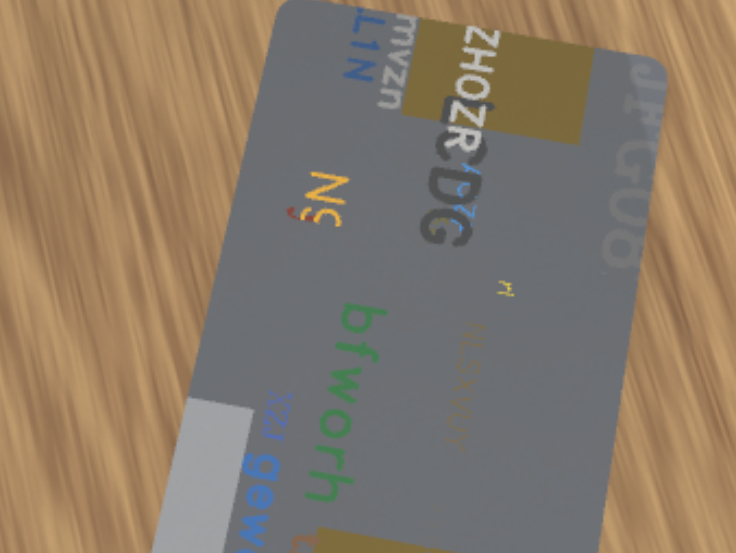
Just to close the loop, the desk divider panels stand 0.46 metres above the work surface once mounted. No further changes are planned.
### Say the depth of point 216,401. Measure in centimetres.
Approx. 18.6 cm

